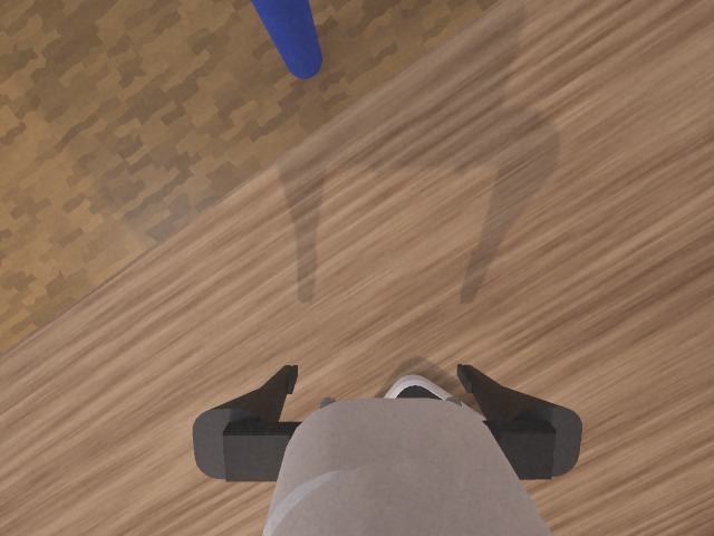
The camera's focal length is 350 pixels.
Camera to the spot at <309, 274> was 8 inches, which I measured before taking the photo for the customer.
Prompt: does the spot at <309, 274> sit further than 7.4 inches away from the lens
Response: yes

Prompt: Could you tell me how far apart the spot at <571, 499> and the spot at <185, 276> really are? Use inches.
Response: approximately 11.2 inches

